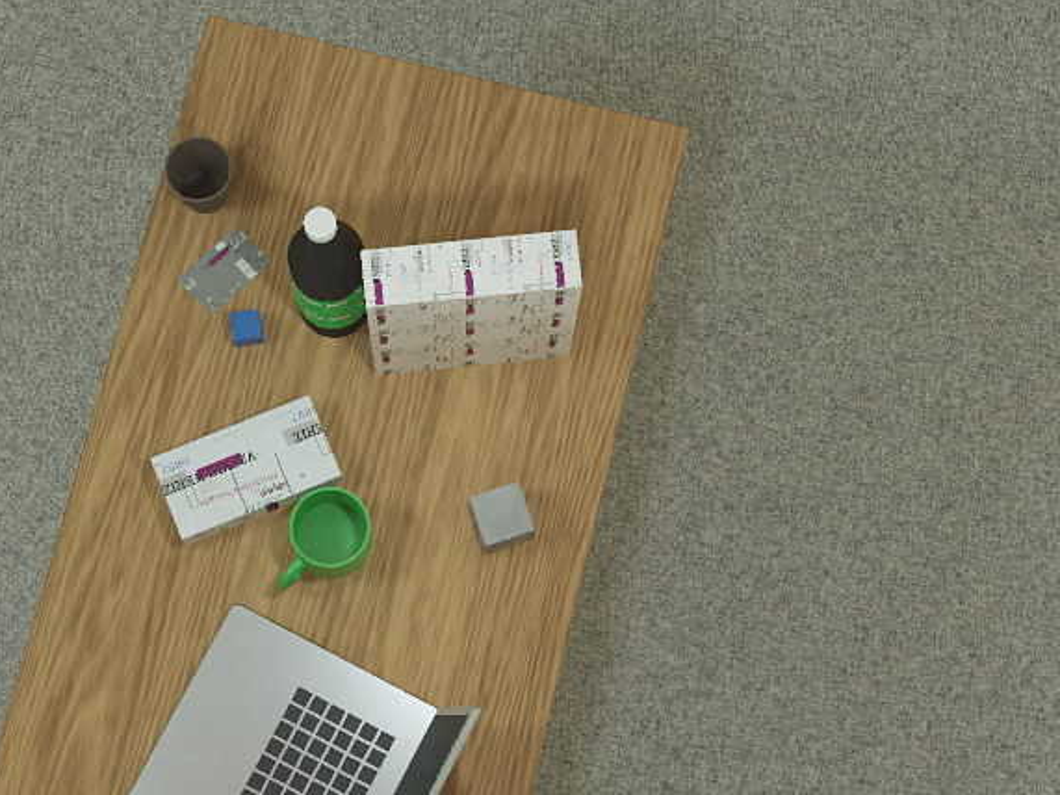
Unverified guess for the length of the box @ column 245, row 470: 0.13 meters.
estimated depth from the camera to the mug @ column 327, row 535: 2.58 meters
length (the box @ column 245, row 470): 0.17 meters
